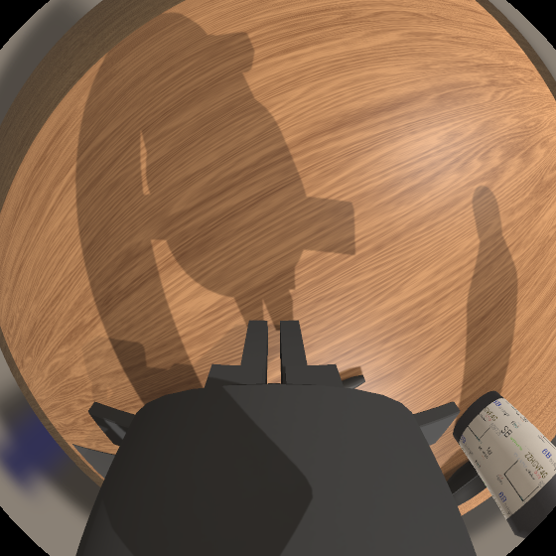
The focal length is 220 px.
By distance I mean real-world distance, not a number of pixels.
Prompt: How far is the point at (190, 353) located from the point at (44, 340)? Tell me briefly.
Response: It comes to 22.9 centimeters.

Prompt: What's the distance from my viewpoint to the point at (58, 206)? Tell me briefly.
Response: That's 12.9 centimeters.

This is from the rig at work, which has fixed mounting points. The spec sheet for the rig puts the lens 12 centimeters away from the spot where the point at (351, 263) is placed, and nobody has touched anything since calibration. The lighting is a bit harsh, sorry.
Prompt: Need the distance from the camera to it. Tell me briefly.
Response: It's 12 centimeters away.

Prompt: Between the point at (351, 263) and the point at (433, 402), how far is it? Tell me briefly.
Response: 14 centimeters

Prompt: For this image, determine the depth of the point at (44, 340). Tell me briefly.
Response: The camera is 15.7 centimeters from the point at (44, 340).

